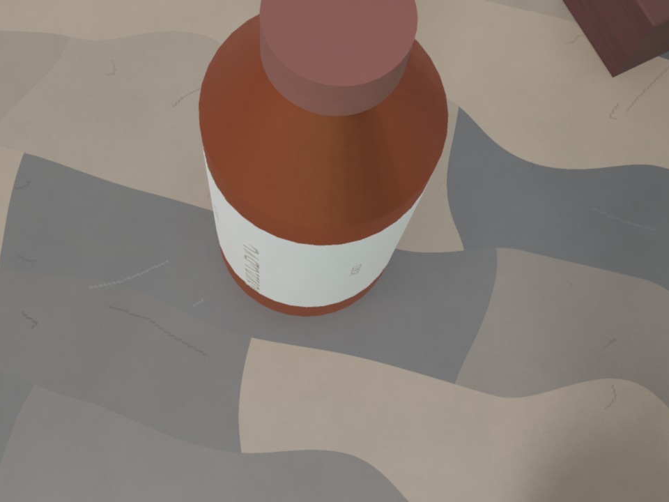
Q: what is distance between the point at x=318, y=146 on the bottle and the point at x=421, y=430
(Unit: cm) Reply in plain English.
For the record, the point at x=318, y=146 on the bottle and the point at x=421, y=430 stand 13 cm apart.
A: 13 cm, as you mentioned.
